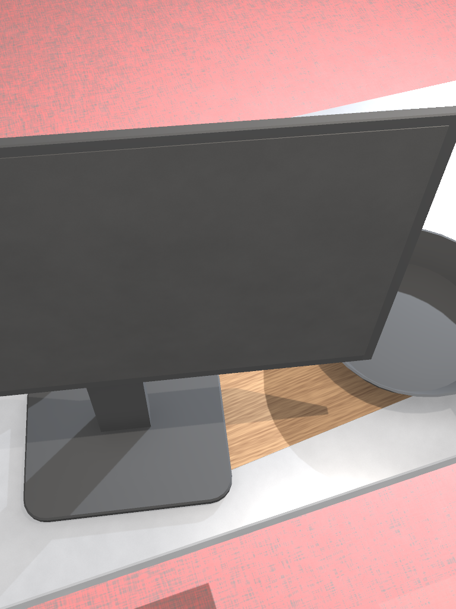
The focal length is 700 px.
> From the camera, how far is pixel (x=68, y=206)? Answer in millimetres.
Estimated at 453 millimetres.
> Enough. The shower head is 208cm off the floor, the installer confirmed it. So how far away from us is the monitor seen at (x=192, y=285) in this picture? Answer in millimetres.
543 millimetres, roughly.
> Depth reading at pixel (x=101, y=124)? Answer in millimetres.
About 2316 millimetres.
